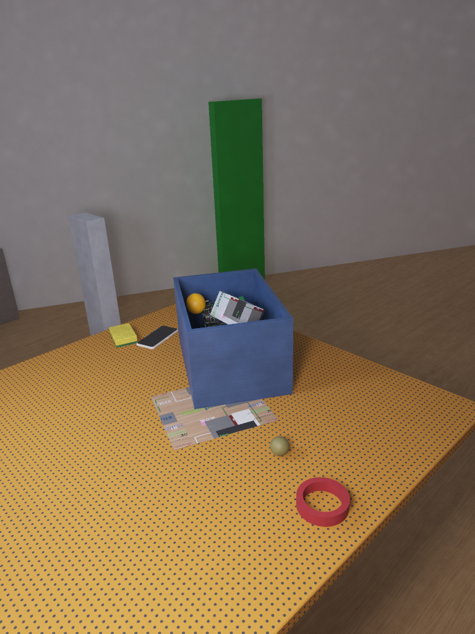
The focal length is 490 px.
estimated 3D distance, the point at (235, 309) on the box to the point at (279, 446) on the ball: 39.4 centimetres
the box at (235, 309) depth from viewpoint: 129.9 centimetres
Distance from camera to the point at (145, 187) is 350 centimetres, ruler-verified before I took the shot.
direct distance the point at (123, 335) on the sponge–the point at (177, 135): 231.5 centimetres
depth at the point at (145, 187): 350 centimetres
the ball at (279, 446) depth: 101.2 centimetres
